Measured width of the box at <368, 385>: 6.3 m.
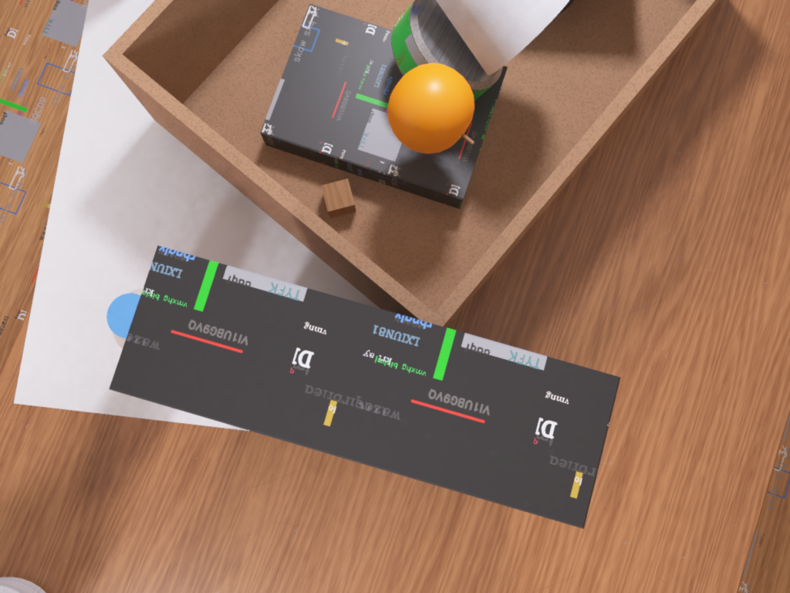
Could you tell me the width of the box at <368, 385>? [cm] It looks closer to 6.3 cm, so I'd double-check that 6.3 m.
